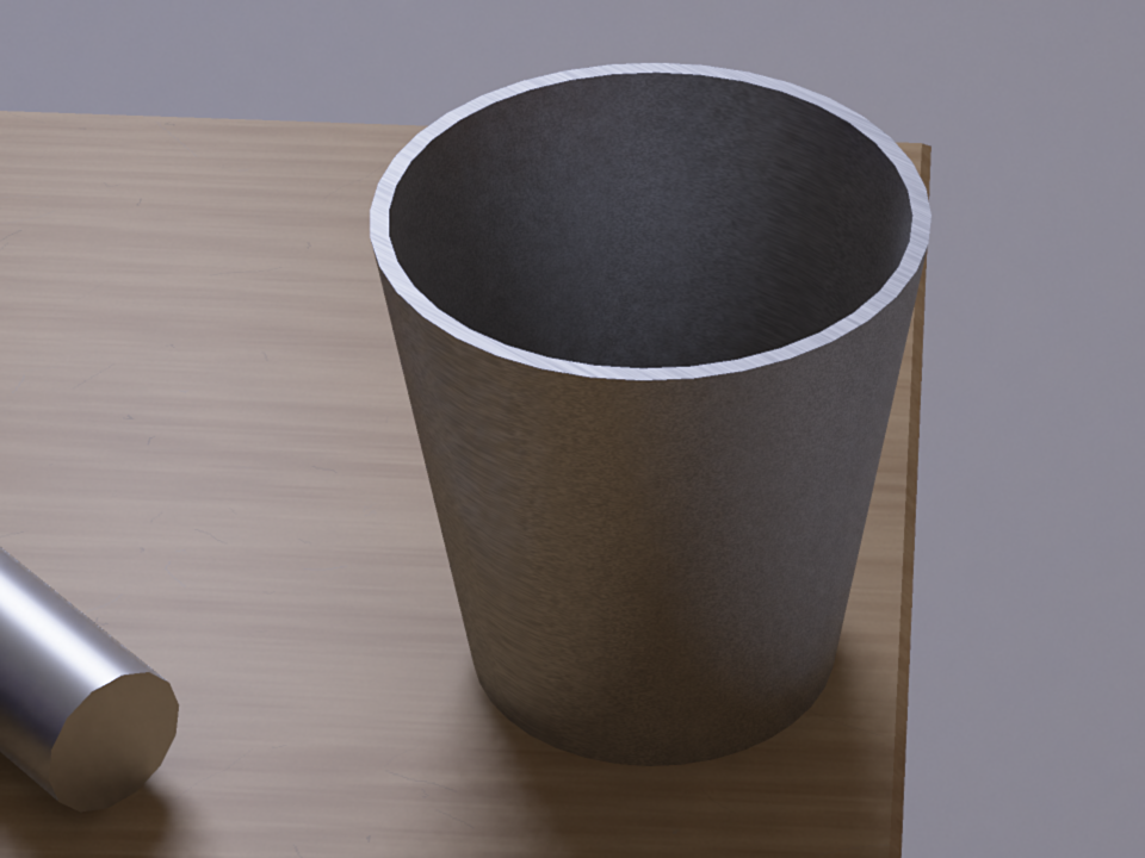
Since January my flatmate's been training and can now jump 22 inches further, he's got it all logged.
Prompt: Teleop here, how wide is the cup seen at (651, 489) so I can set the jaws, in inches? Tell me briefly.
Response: Roughly 3 inches.

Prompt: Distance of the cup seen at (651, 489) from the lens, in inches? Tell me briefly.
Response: 26 inches.

